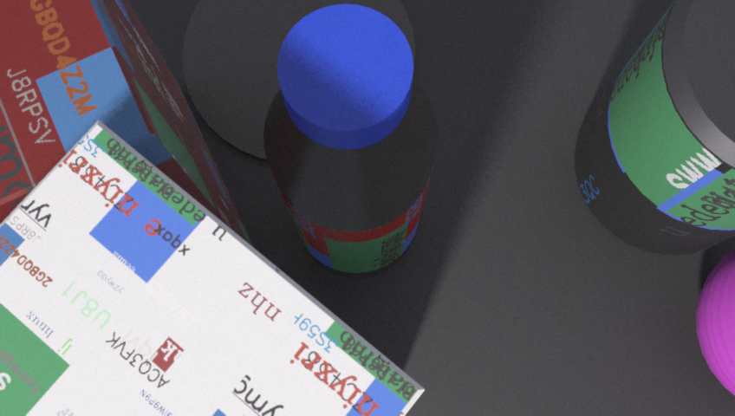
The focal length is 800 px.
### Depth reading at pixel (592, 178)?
approximately 30.6 cm

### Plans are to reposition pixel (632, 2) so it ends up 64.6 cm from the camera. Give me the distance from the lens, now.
approximately 34.8 cm

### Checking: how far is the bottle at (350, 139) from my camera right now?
approximately 17.9 cm

